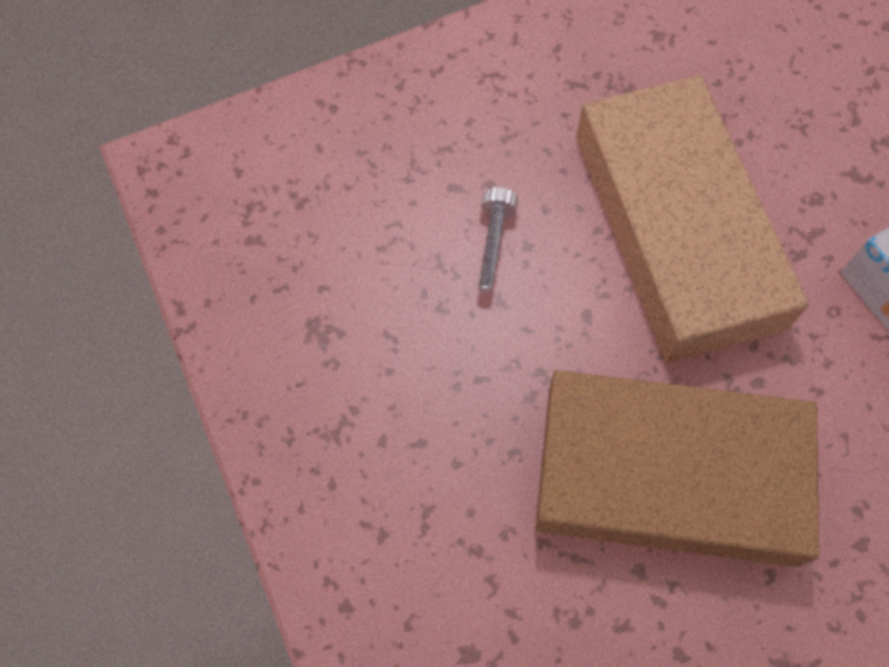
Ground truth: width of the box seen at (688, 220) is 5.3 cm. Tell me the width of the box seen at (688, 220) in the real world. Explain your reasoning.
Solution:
True size = 5.3 cm (given)
No estimate is needed, so the answer is 5.3 cm.
